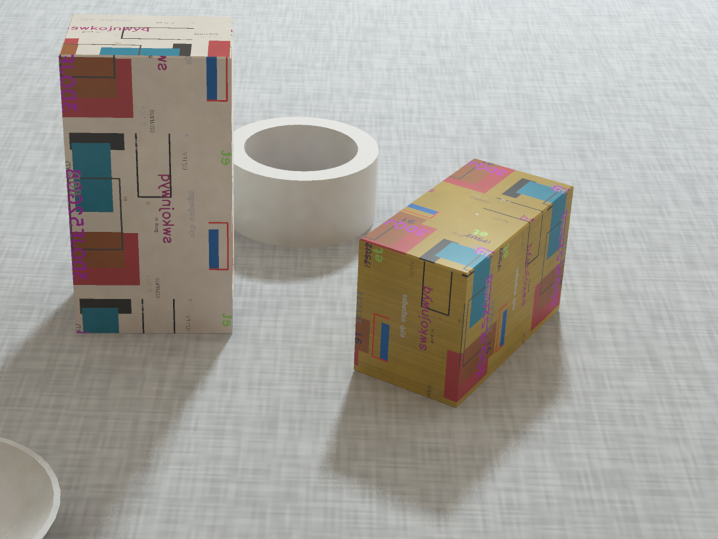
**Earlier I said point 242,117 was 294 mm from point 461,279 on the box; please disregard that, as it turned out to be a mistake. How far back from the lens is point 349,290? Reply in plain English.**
901 mm.

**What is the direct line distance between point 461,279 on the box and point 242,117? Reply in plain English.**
Straight line: 421 mm.

